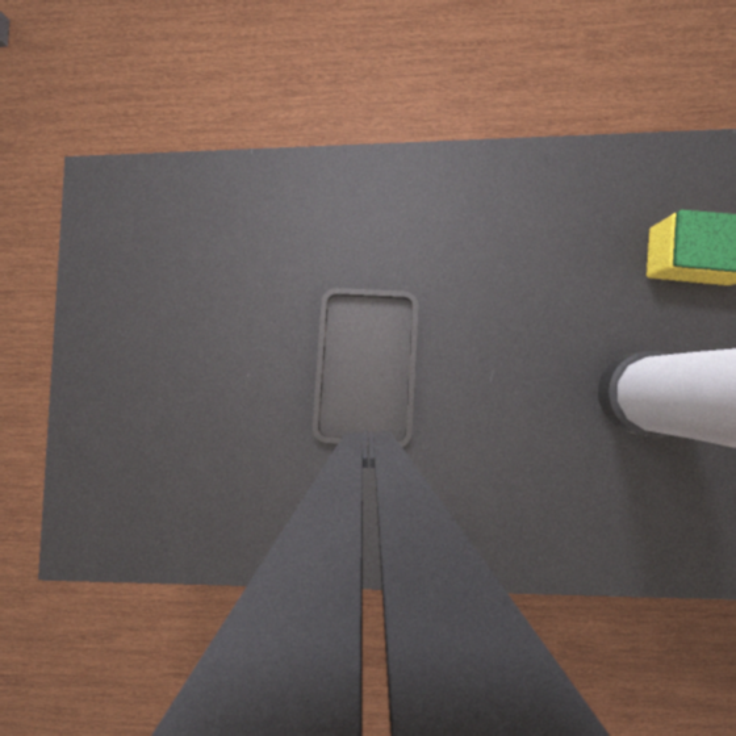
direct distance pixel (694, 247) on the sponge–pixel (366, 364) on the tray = 0.354 m.
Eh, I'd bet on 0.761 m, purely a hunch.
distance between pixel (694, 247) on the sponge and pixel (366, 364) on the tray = 0.354 m.
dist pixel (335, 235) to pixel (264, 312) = 0.124 m.
